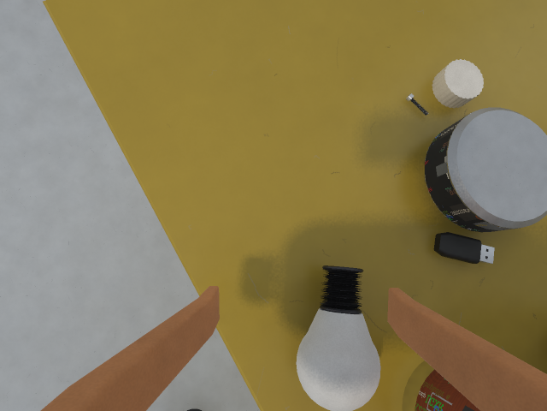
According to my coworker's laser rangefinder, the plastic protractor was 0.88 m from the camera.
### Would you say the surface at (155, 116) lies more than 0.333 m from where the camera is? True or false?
False.

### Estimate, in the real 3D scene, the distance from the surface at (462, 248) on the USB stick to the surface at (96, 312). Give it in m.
Roughly 0.944 m.

